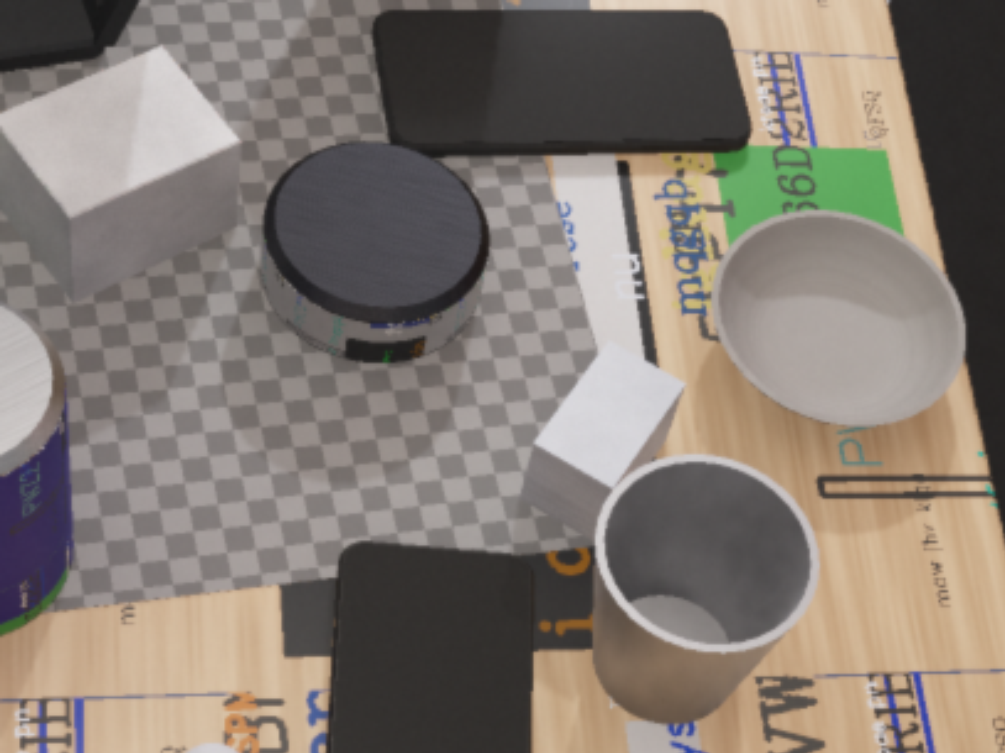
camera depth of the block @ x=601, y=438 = 876 mm
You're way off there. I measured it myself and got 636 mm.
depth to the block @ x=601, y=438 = 636 mm
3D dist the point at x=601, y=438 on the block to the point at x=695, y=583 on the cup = 46 mm
